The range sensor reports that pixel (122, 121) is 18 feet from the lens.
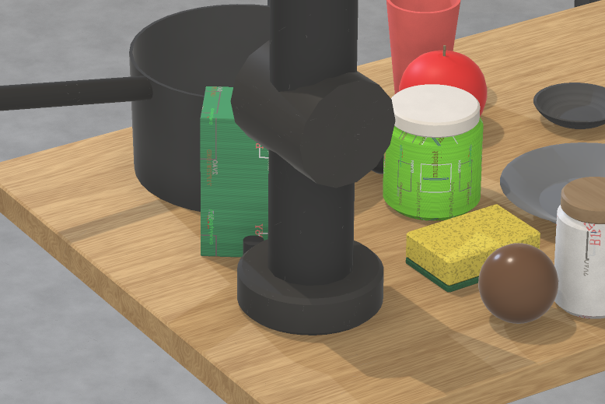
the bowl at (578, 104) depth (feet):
12.4
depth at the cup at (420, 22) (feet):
12.3
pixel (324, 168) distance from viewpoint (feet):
10.7
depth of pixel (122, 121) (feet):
18
